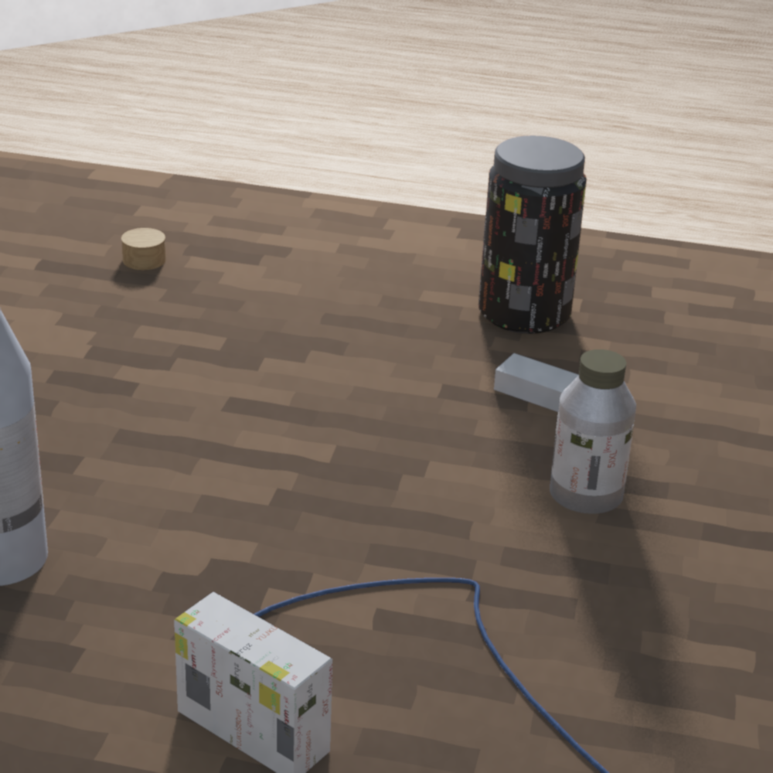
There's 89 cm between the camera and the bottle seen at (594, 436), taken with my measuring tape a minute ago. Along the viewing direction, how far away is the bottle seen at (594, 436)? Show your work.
Distance ≈ 89.0 cm (from the question)
Answer: 89.0 cm
